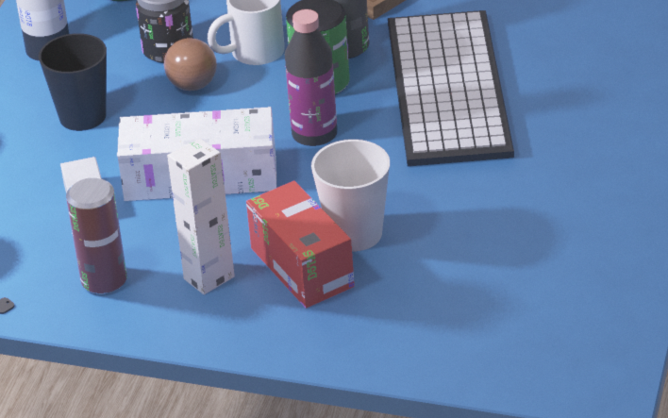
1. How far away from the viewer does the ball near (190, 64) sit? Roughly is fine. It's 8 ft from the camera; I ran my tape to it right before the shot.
8 ft
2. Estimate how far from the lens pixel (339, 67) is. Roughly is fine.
8 ft
